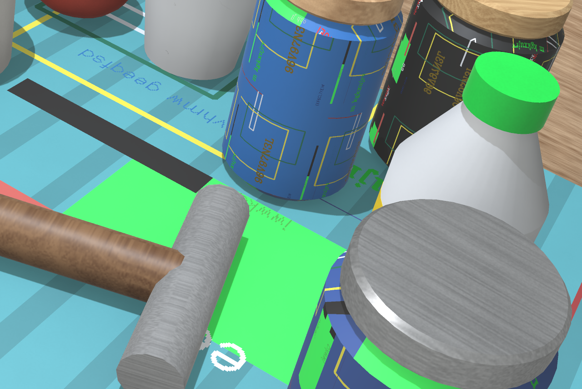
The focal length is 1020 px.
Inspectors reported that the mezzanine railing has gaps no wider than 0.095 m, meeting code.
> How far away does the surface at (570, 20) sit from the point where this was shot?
About 0.892 m.
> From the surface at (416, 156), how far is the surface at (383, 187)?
Just about 0.023 m.
